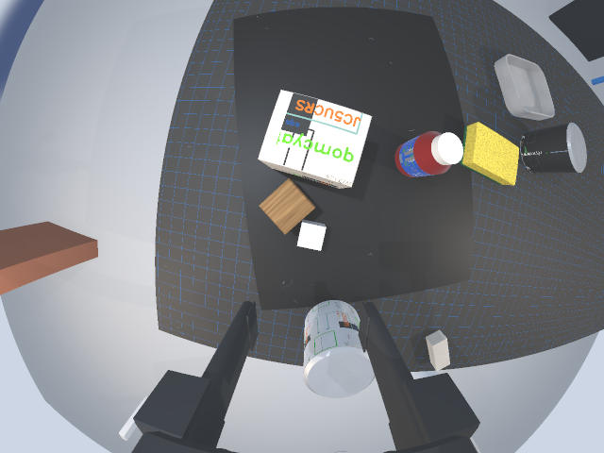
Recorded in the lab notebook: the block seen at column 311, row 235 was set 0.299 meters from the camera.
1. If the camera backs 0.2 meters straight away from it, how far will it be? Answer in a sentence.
That comes to 0.499 meters.
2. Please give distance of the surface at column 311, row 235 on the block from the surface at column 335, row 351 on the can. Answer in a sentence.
It comes to 0.143 meters.
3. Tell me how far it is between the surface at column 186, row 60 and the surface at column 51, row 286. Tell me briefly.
2.405 meters
